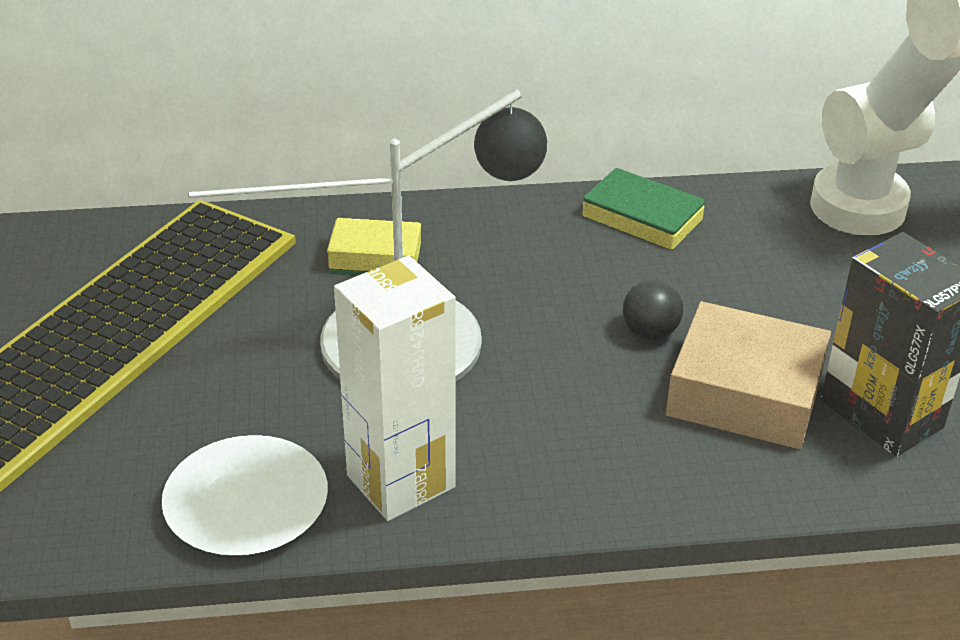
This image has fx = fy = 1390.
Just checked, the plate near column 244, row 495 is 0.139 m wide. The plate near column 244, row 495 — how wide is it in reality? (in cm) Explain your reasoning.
Real size = 13.9 cm (given)
No estimate is needed, so the answer is 13.9 cm.
